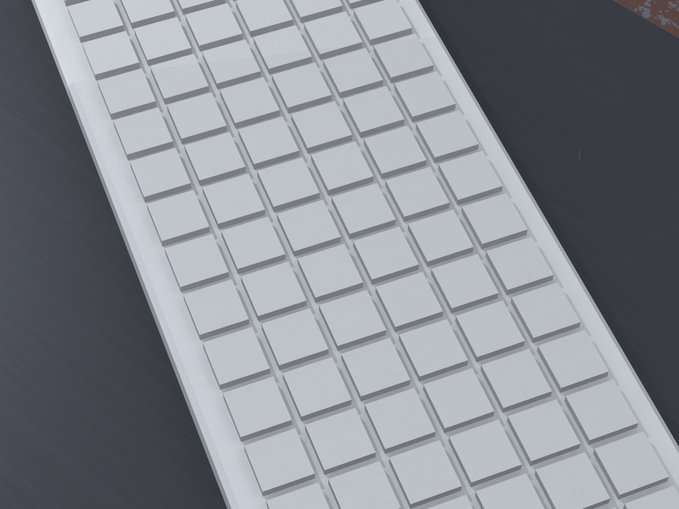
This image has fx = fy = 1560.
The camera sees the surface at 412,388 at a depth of 46.6 cm.
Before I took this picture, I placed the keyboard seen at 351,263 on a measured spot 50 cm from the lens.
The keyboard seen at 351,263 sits 50 cm from the camera.
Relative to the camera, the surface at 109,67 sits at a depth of 54.8 cm.
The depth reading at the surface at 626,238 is 52.8 cm.
